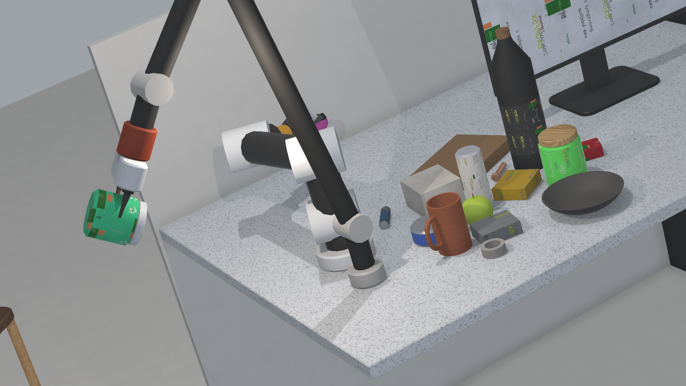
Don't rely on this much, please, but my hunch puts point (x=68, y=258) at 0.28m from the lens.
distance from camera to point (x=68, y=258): 5.67m.
